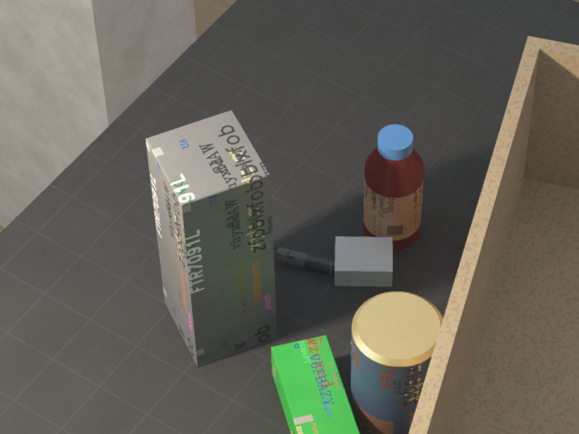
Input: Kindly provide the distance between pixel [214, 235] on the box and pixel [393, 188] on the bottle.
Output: Approximately 0.2 m.
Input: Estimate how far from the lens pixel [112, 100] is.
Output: Approximately 2.4 m.
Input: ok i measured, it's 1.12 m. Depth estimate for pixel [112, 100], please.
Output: 1.12 m.
